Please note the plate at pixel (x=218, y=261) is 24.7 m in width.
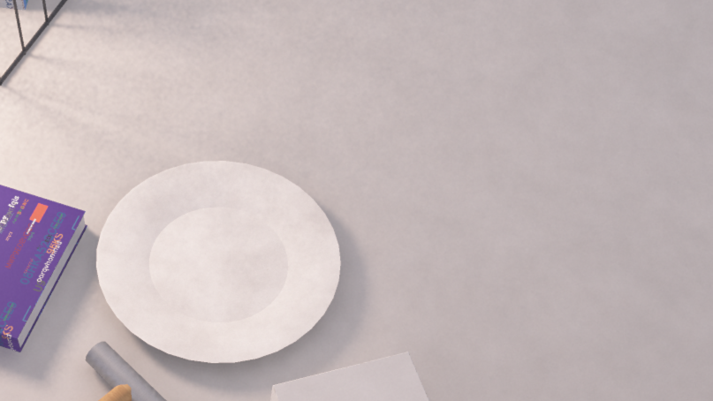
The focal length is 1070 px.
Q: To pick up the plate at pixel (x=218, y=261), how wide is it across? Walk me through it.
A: 24.7 m can't be right, so I'll go by the picture.
Depth ~ 109.3 cm
Endpoints: (96, 261), (339, 261)
Span in pixels = 339 - 96 = 243 px
True span = depth * span in pixels / focal length = 109.3 * 243 / 1070 = 24.8 cm
